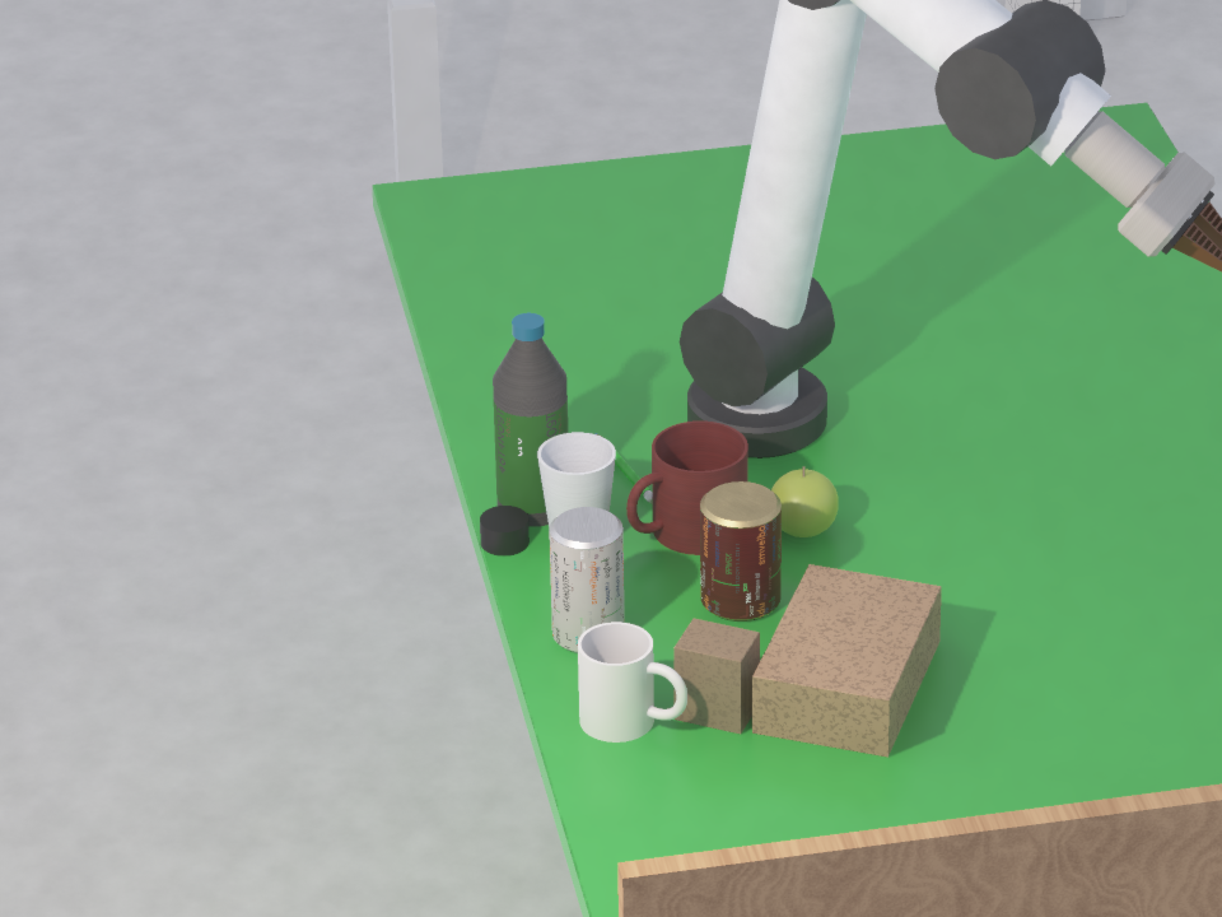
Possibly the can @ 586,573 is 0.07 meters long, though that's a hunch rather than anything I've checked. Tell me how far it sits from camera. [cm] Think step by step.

Physical span ≈ 10.9 cm
Endpoints: (586, 507), (588, 628)
Span in the image = √((588 - 586)² + (628 - 507)²) = 121 px
Focal length ≈ 4360 px
Distance from the camera = focal length · physical span / span in the image = 4360 · 10.9 / 121 = 392.8 cm
